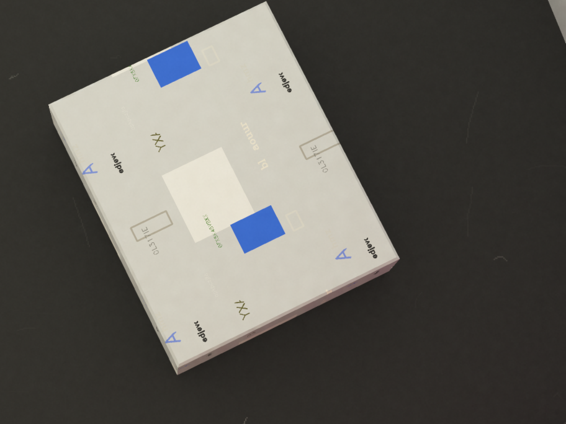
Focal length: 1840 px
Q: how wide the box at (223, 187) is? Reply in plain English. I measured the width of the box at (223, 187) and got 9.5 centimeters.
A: 9.5 centimeters wide.
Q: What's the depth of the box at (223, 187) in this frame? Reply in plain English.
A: 70.2 centimeters.
